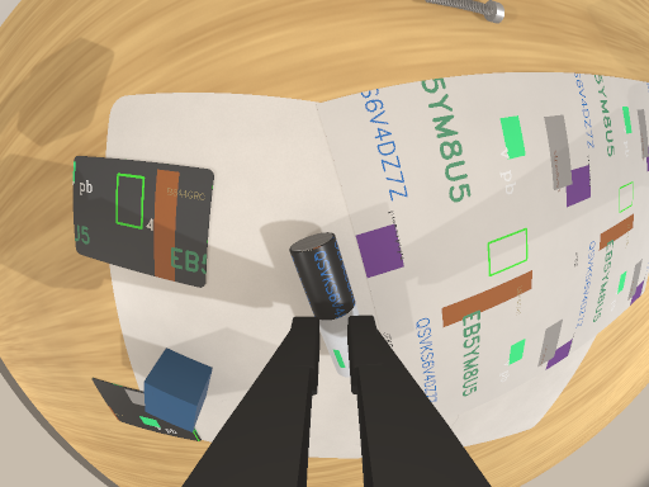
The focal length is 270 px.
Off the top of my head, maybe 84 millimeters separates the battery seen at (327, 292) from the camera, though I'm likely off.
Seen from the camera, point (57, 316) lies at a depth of 123 millimeters.
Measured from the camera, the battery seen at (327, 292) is 100 millimeters away.
